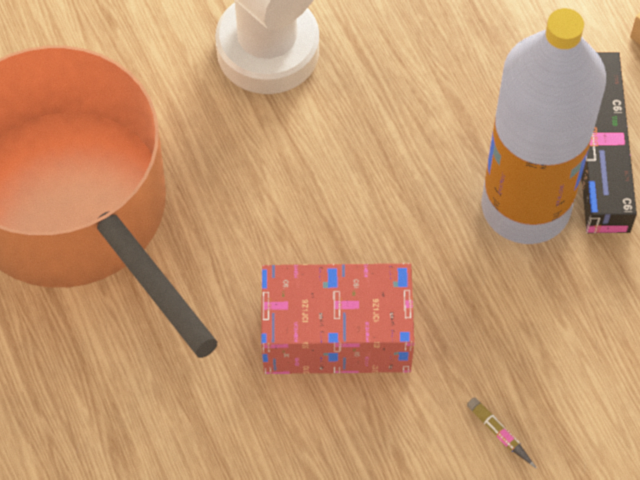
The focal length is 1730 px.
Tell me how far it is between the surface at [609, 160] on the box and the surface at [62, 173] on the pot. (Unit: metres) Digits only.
0.53
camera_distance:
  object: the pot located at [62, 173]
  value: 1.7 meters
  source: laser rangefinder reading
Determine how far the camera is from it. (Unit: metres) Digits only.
1.7
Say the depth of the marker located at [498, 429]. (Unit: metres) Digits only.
1.57
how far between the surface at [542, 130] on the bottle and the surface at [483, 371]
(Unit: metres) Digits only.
0.25
